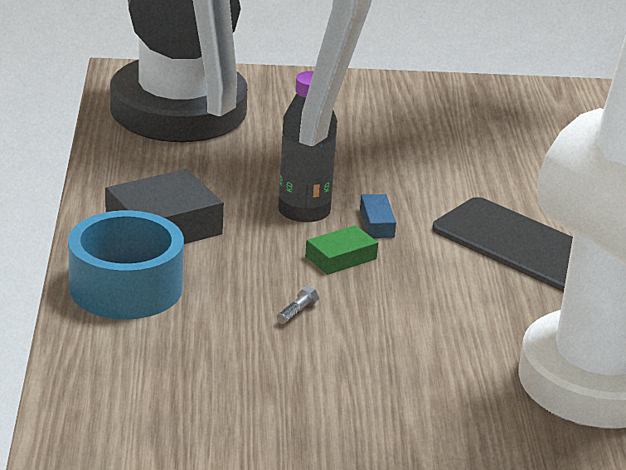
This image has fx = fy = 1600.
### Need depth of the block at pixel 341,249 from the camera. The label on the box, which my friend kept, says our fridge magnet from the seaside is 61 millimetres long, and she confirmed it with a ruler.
Looks like 1401 millimetres.

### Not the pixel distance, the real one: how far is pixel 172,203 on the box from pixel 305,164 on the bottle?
Looks like 126 millimetres.

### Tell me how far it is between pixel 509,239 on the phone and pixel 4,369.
It's about 1481 millimetres.

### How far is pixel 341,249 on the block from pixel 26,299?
It comes to 1619 millimetres.

